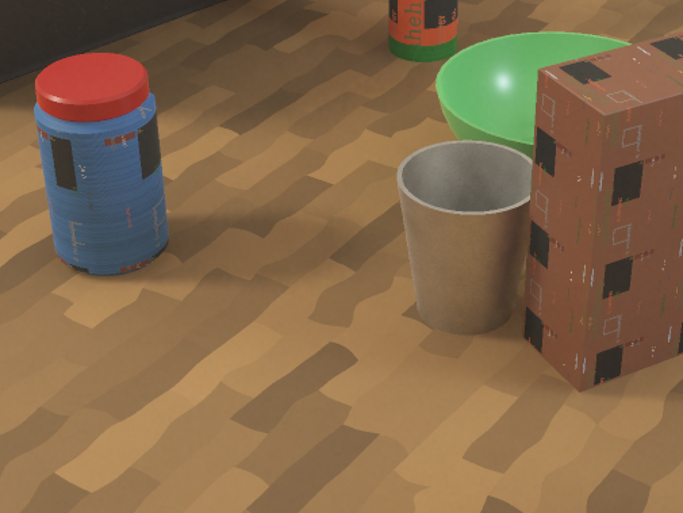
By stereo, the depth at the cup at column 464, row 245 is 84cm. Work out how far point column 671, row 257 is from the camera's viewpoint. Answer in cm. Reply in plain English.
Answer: Depth: 81.7cm.
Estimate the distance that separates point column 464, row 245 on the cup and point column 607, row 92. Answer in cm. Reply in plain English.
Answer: 13.7cm
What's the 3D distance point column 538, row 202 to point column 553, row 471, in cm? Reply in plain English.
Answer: Straight line: 15.5cm.
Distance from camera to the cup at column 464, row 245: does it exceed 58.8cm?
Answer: Yep.
